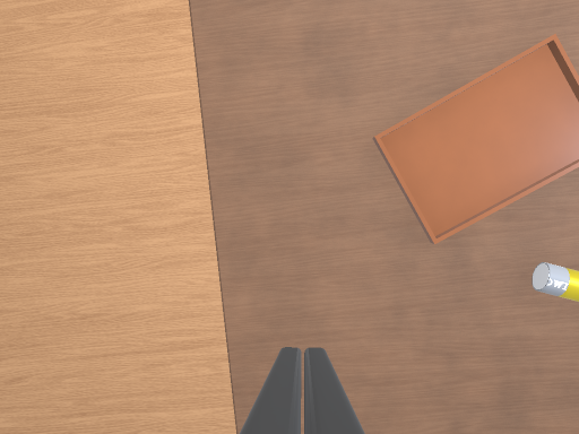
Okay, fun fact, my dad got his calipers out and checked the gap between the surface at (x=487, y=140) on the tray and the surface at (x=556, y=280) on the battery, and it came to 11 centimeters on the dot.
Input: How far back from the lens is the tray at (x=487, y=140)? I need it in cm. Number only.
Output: 31
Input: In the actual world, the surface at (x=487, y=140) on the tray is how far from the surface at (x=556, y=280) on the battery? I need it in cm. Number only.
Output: 11
